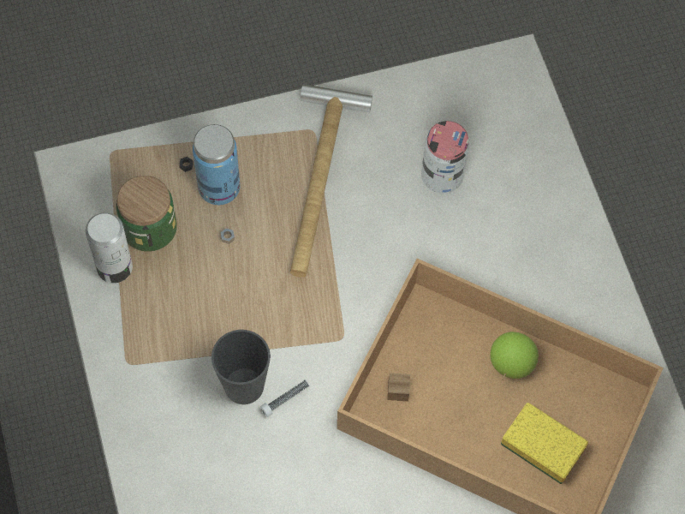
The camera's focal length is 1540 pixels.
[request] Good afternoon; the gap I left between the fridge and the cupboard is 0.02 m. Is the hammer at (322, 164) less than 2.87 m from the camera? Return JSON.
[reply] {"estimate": true}
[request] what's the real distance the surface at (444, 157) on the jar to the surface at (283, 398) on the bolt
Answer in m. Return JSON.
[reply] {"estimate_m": 0.42}
